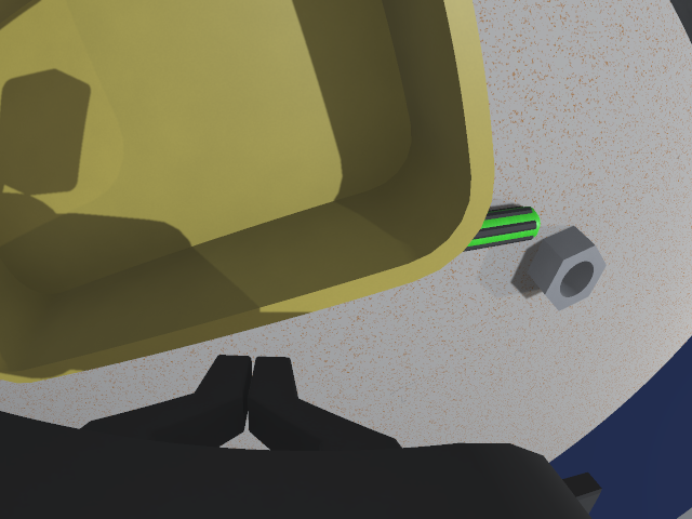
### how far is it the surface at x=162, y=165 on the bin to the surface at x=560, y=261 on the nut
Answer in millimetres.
190 millimetres

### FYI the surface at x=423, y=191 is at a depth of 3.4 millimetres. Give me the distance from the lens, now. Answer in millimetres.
That 3.4 millimetres doesn't fit this picture. I'd estimate 138 millimetres.

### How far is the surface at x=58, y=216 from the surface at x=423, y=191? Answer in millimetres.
151 millimetres

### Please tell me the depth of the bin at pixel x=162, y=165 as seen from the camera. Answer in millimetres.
139 millimetres

